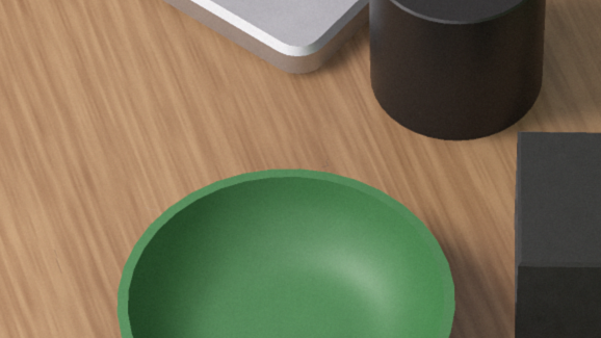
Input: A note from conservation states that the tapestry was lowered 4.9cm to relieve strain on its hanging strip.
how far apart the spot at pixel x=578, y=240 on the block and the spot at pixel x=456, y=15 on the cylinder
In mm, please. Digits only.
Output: 79
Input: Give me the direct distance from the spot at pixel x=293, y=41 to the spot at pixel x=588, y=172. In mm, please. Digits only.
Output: 114
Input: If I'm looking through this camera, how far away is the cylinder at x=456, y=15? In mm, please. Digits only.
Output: 1117
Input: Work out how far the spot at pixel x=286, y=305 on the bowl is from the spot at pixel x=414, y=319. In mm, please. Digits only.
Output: 38
